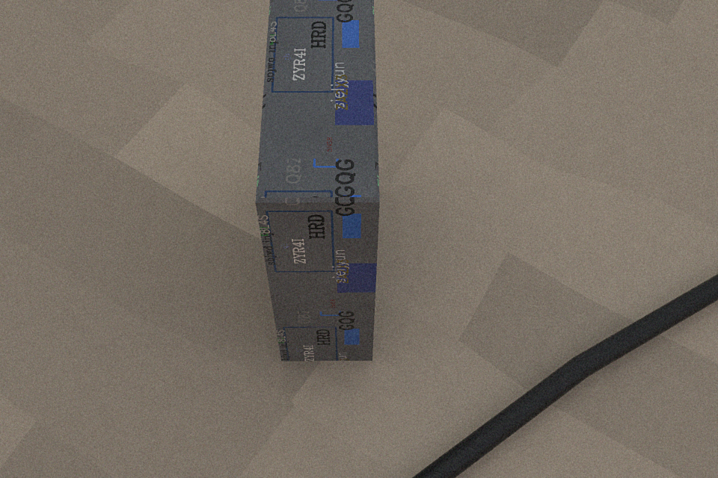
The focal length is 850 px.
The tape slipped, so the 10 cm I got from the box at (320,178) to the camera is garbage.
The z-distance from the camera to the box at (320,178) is 18 cm.
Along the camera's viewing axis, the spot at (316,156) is 19 cm out.
